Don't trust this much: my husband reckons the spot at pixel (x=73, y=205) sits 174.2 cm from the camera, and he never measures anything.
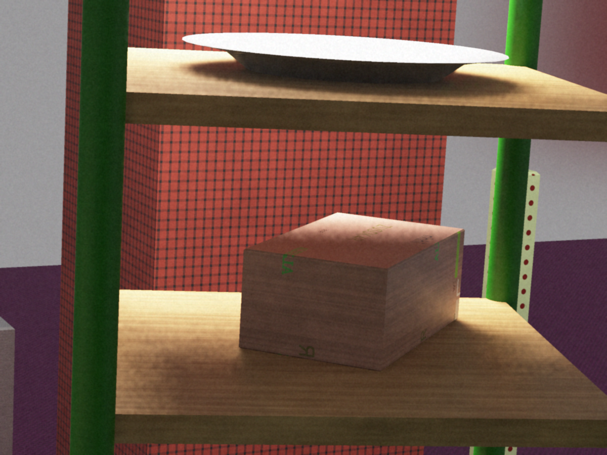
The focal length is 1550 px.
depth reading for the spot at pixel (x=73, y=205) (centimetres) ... 223.8
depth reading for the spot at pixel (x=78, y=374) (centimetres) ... 71.4
